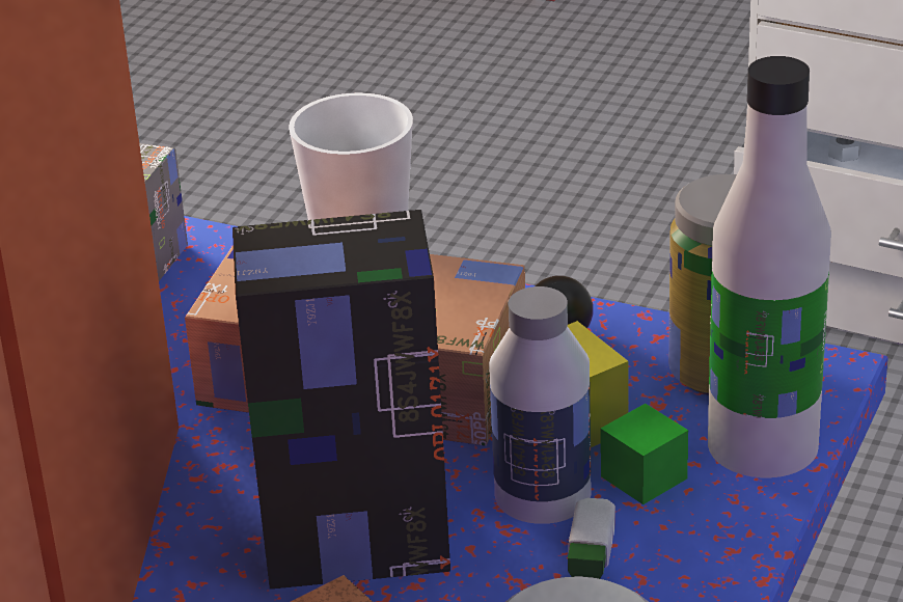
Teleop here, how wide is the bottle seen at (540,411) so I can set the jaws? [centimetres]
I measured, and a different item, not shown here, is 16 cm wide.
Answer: 5.1
